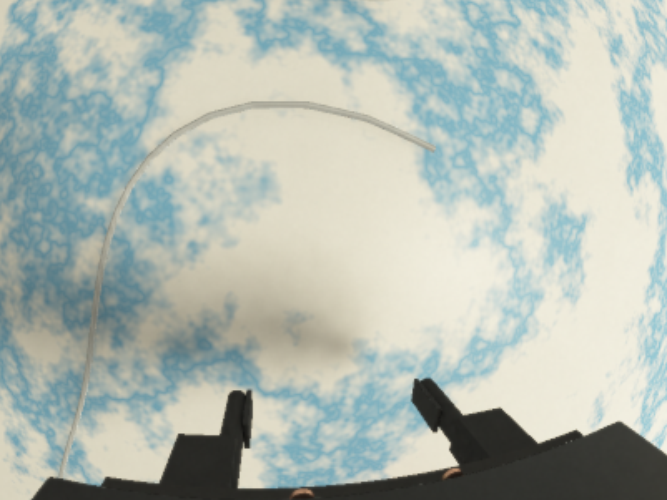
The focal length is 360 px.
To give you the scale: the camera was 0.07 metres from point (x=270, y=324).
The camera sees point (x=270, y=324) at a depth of 0.07 metres.
